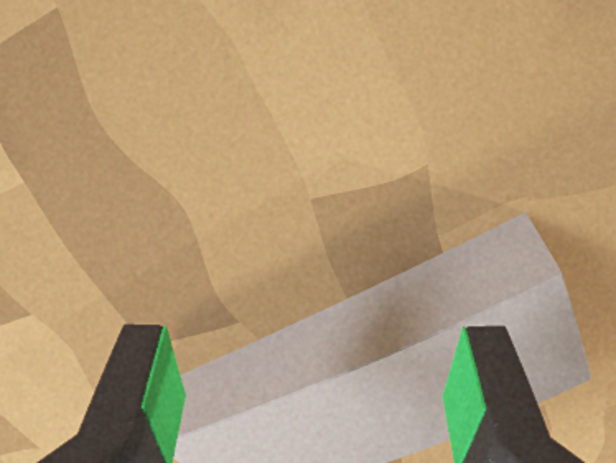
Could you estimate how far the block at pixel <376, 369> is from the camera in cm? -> 15
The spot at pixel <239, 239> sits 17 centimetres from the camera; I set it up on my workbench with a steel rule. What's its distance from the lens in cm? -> 17
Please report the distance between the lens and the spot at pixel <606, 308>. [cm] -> 20
